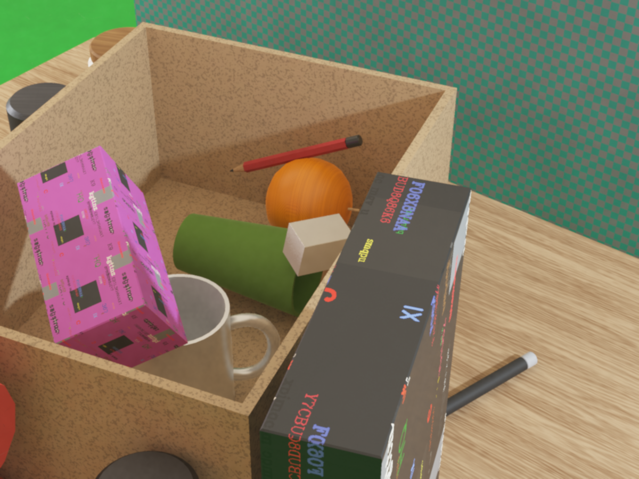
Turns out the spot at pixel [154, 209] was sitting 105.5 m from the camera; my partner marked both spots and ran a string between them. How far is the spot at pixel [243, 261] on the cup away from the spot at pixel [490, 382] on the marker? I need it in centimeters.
About 22.1 cm
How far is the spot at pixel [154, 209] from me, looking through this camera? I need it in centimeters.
About 105.5 cm, going by the photo. Is 105.5 m a typo?
